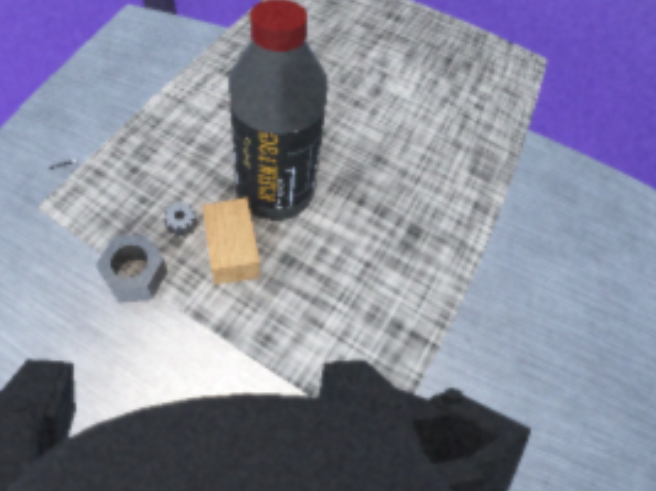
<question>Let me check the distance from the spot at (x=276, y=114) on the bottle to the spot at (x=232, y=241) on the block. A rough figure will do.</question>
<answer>It's about 9 cm.</answer>
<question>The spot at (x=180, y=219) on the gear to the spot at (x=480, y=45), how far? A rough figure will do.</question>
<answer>Somewhere around 35 cm.</answer>
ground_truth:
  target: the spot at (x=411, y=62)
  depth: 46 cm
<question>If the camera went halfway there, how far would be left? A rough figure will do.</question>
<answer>That would be 23 cm.</answer>
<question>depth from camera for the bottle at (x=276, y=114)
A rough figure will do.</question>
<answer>It's 27 cm away.</answer>
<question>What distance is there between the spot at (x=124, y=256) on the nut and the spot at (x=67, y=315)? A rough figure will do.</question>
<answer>Straight line: 5 cm.</answer>
